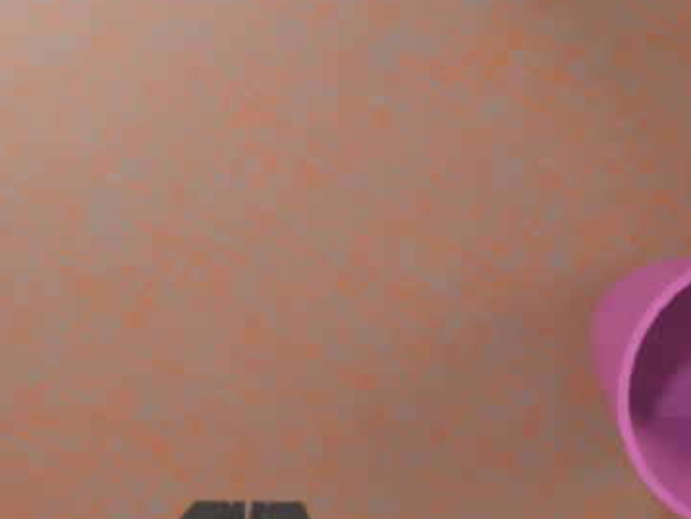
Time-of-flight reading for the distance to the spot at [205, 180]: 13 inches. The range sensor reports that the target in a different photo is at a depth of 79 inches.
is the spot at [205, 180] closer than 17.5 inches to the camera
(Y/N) Y
